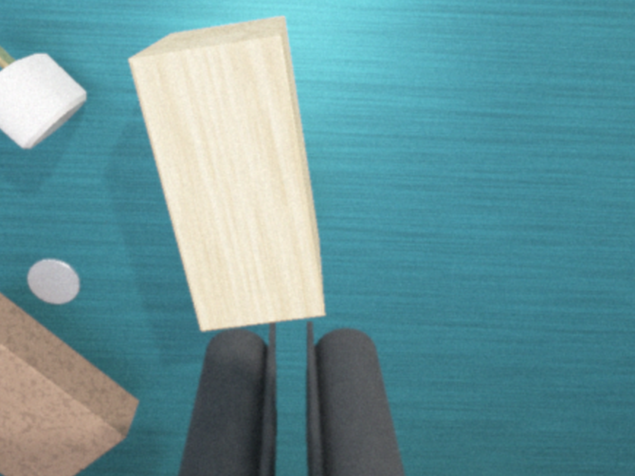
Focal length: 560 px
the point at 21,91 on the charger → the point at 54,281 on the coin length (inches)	4
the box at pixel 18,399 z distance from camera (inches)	10
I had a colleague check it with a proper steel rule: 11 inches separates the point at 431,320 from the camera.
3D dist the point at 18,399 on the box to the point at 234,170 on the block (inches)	7
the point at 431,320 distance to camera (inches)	11
